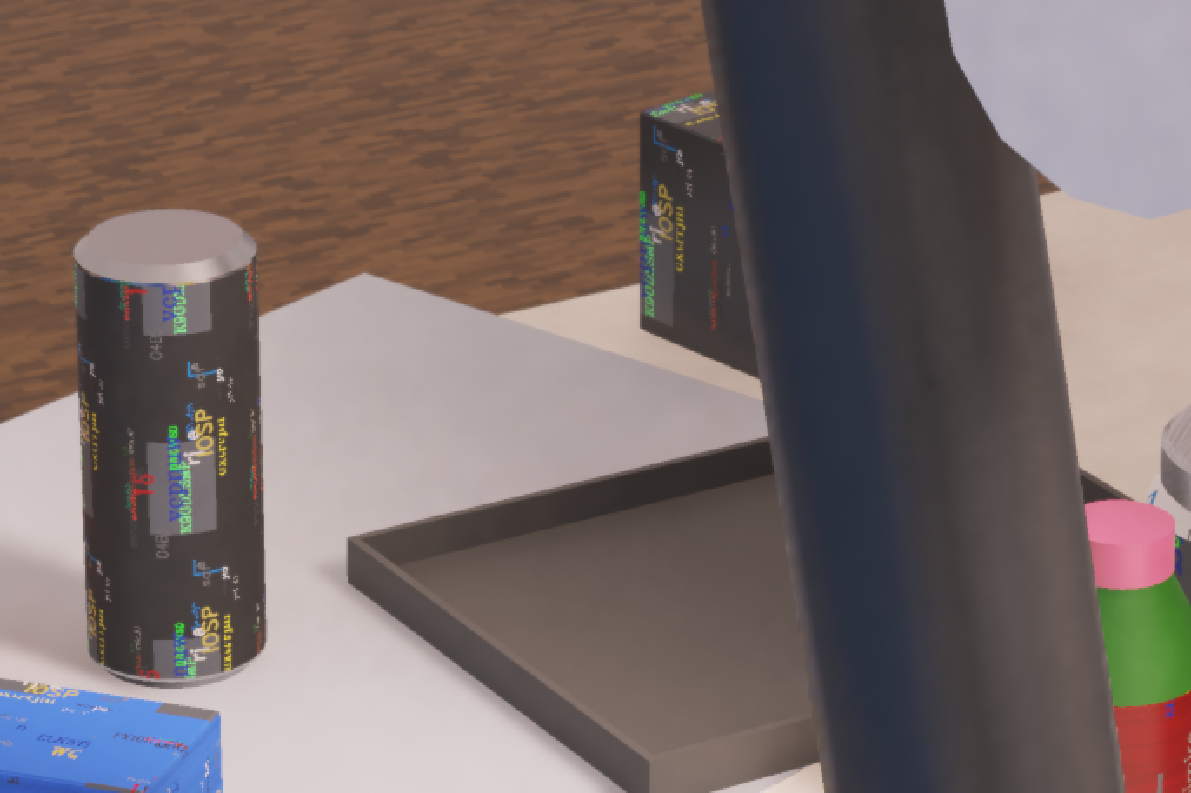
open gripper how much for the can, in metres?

0.05 meters

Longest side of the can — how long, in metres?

0.14 meters

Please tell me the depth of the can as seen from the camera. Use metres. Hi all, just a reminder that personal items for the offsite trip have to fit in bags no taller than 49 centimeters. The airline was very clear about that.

1.75 meters

